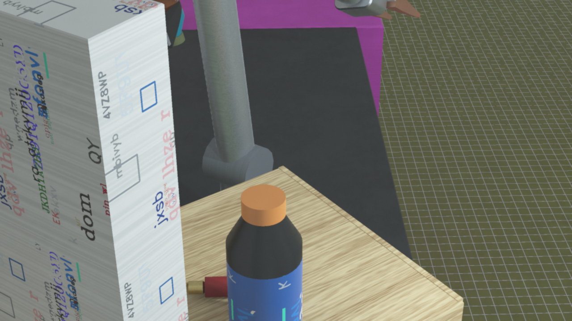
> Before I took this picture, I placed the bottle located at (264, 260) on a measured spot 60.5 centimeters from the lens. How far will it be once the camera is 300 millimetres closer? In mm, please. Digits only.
305
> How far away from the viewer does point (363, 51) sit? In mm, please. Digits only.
1880
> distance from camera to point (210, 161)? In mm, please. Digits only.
1198
